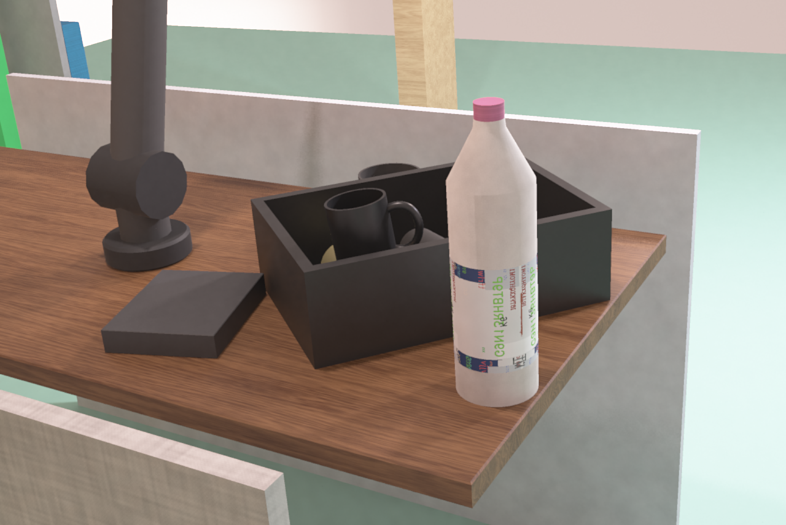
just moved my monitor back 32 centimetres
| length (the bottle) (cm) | 31.6 |
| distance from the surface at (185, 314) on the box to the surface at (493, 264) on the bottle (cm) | 42.9 |
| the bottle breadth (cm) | 8.6 |
